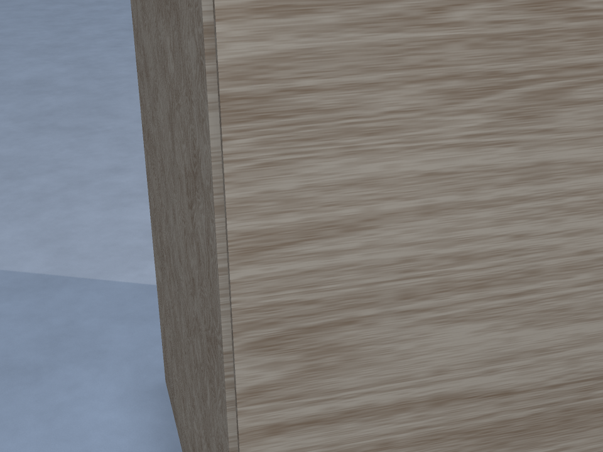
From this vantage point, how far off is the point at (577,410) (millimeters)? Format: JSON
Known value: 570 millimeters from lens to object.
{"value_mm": 570}
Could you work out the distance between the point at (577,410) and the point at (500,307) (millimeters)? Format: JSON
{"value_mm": 101}
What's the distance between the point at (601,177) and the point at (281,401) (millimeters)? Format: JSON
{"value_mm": 217}
